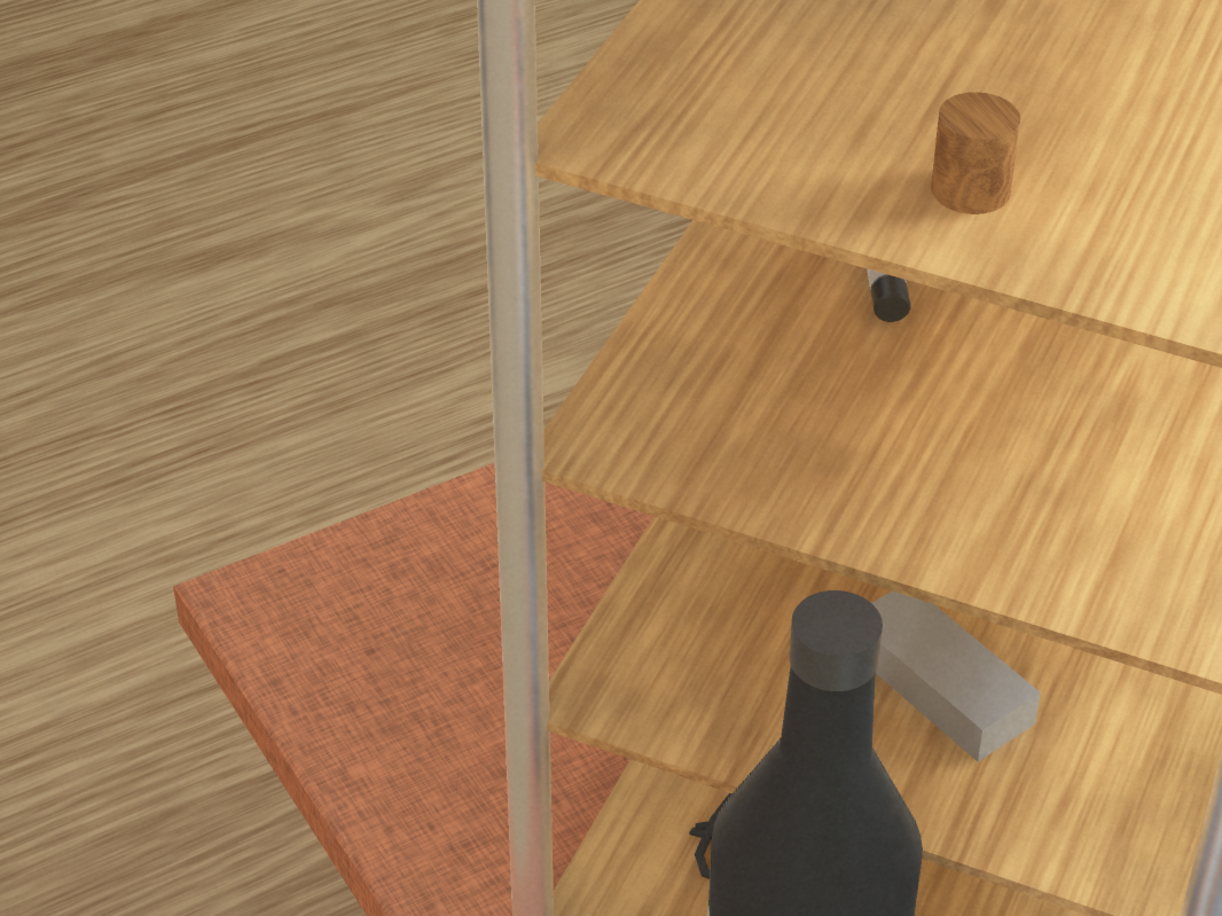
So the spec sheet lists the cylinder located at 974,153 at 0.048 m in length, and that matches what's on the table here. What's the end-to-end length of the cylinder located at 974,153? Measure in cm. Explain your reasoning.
Actual size = 4.8 cm (as stated)
So the length is 4.8 cm.
